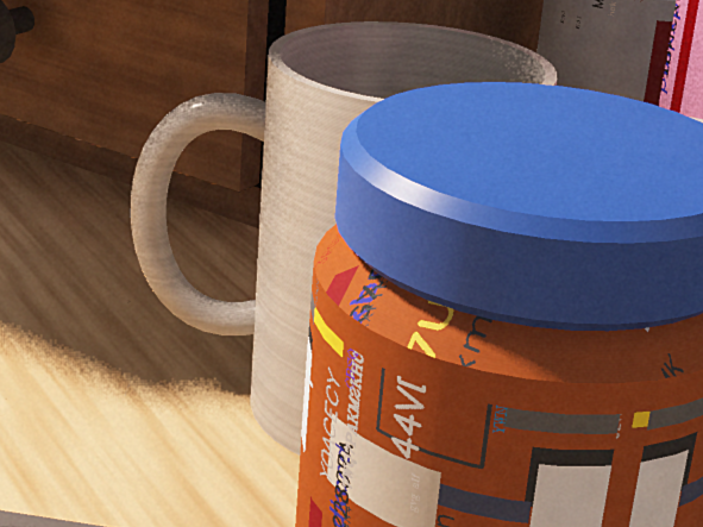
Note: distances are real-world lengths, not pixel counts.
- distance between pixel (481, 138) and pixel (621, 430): 0.045 meters
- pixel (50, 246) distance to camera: 0.524 meters
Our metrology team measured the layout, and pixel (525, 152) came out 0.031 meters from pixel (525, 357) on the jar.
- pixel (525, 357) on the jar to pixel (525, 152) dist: 0.031 meters
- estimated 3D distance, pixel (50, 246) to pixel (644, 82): 0.234 meters
